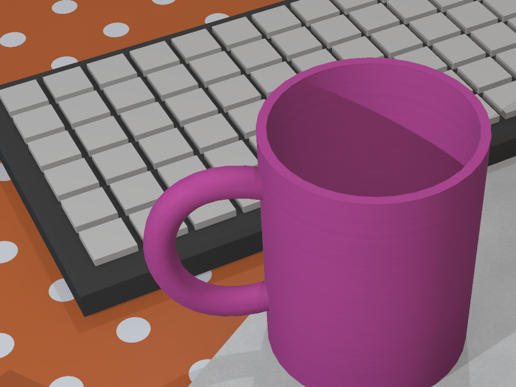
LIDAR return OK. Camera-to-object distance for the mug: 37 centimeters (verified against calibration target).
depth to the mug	37 centimeters
